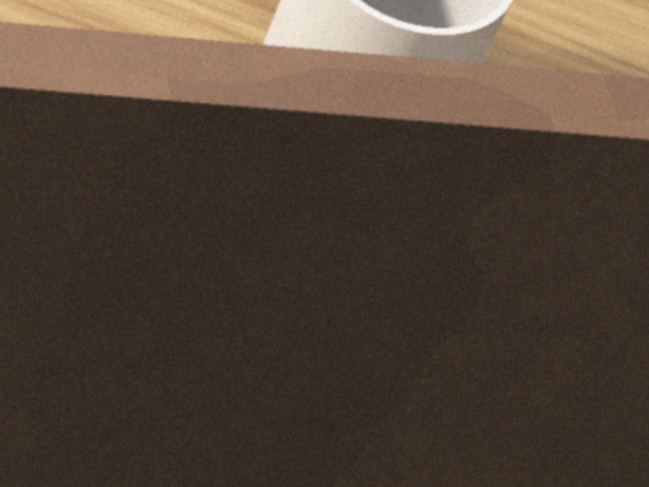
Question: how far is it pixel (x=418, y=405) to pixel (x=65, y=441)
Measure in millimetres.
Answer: That's roughly 92 mm.

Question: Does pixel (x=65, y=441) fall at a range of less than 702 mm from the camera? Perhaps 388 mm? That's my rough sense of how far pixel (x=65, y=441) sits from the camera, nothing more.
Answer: no

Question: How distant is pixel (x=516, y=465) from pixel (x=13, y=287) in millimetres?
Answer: Approximately 165 mm.

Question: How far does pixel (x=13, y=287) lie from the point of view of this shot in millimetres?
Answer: About 946 mm from the camera.

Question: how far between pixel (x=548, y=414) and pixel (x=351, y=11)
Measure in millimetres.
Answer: My estimate is 463 mm.

